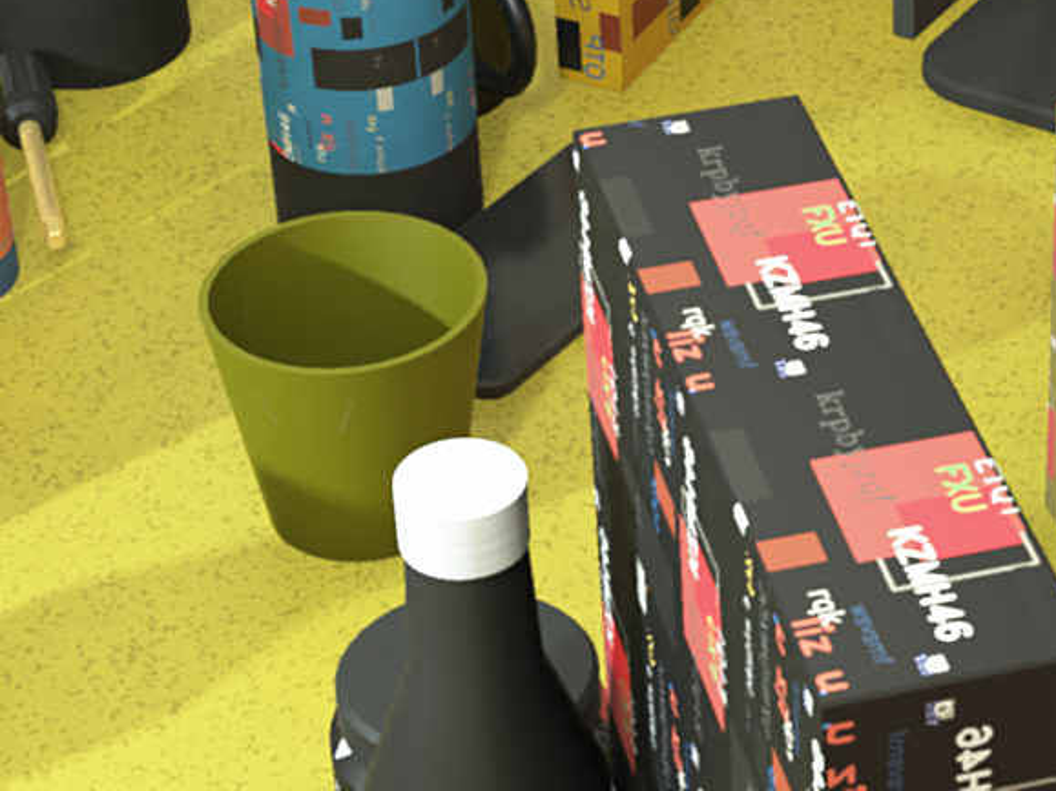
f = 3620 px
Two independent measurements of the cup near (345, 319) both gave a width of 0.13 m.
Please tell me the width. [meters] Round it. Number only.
0.13
